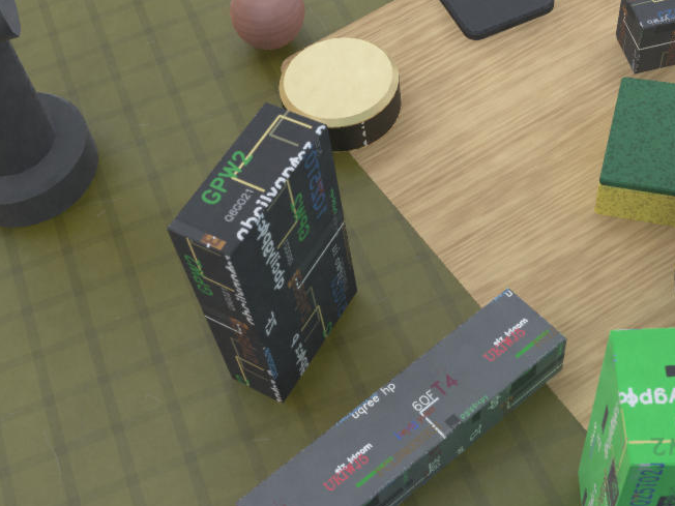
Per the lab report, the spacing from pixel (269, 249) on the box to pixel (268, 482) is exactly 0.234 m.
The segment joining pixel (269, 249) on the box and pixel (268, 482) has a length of 0.234 m.
